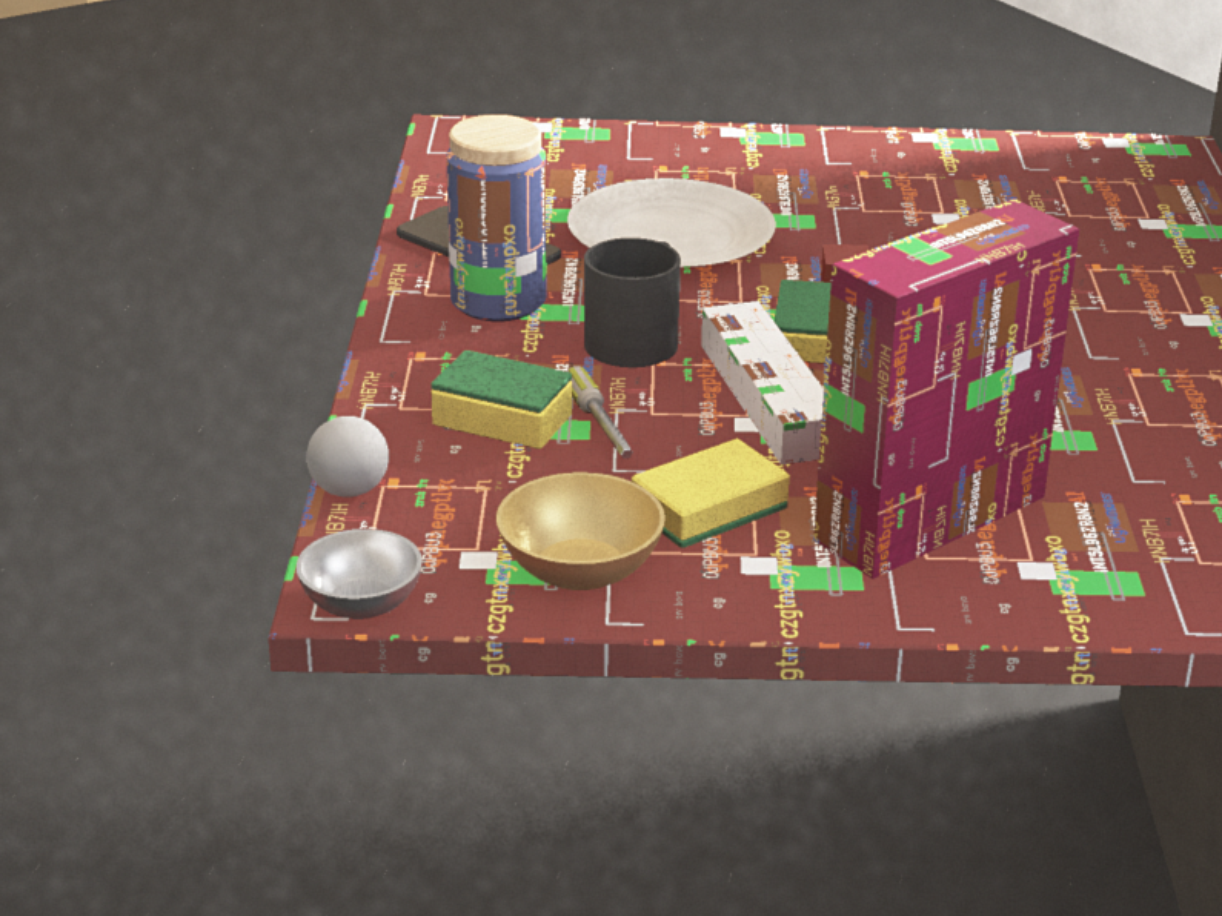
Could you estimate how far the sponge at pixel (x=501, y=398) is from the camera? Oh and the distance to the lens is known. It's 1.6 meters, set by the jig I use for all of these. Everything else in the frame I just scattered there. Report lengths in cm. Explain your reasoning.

Depth = 160.0 cm (from the question)
Answer: 160.0 cm
